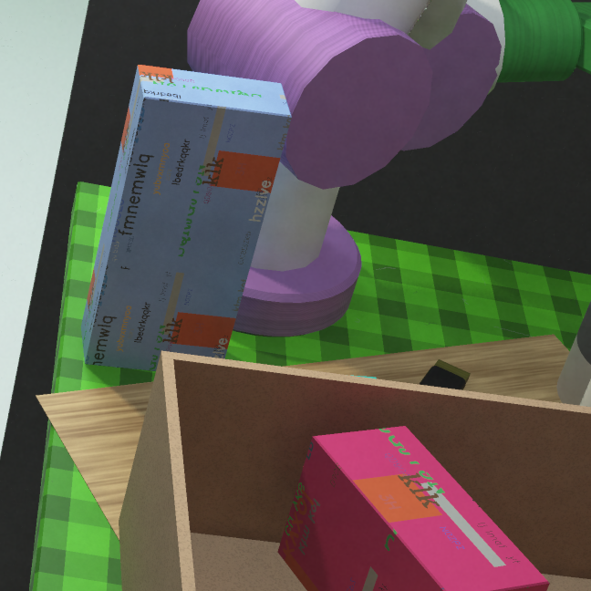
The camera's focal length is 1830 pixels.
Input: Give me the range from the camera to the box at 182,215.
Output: 1072 millimetres
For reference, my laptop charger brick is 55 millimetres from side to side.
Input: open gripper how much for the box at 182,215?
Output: 91 millimetres
